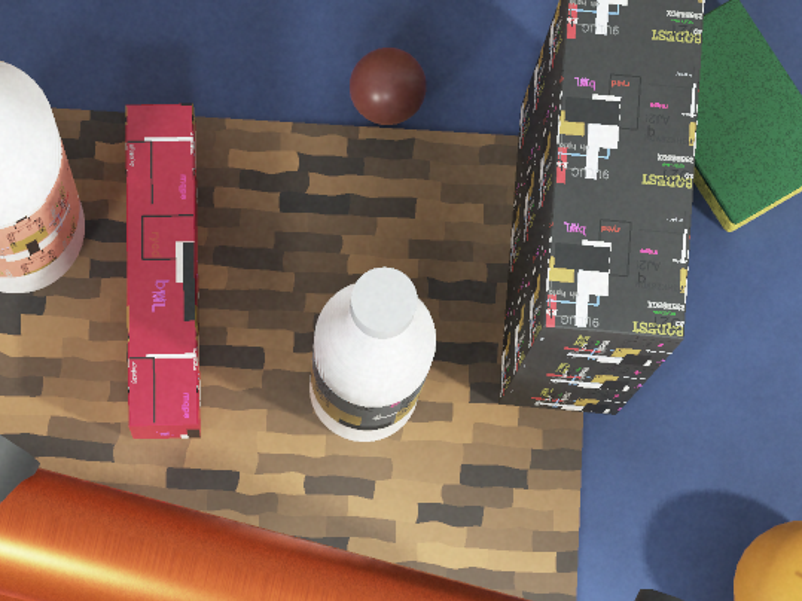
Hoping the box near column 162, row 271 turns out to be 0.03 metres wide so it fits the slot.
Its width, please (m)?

0.04 metres

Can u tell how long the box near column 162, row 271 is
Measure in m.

0.18 metres

